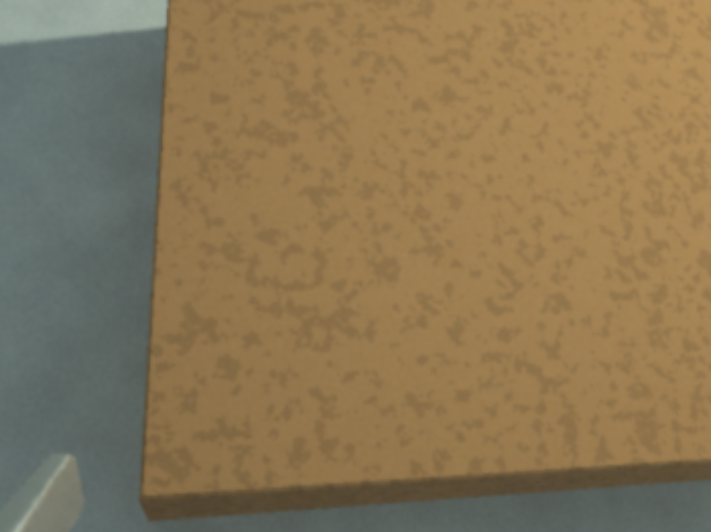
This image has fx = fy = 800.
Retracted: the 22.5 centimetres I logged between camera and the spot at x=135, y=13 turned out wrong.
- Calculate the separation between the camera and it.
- ~28.5 centimetres
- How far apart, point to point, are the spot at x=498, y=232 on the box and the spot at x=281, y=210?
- ~5.8 centimetres
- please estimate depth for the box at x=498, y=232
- ~21.6 centimetres
